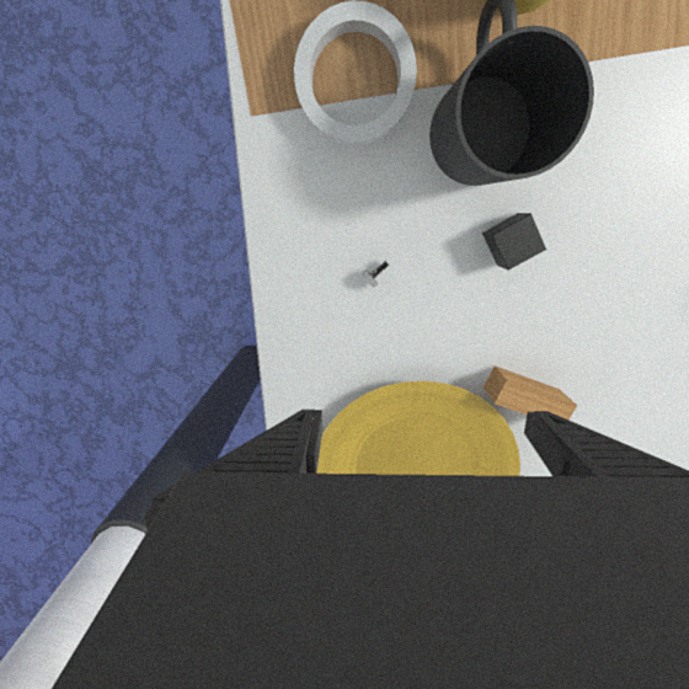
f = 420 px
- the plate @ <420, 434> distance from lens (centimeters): 47.4
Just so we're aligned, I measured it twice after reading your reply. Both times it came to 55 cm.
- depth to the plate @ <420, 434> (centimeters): 55
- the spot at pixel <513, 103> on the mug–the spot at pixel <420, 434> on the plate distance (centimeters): 39.2
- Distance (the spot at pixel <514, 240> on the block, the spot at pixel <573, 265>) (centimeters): 9.9
